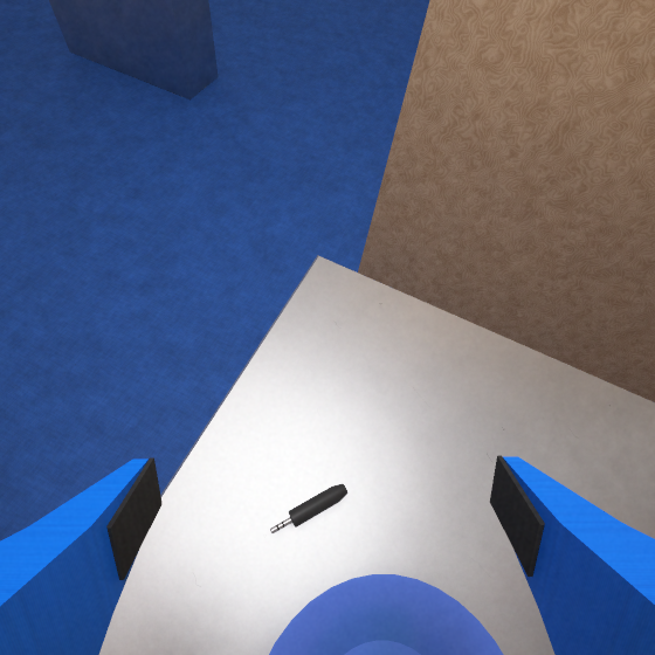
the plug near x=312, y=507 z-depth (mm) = 249
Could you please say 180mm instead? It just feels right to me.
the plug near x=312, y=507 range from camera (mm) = 249
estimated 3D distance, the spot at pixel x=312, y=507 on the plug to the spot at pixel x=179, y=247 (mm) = 1083
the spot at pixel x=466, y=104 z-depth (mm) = 445
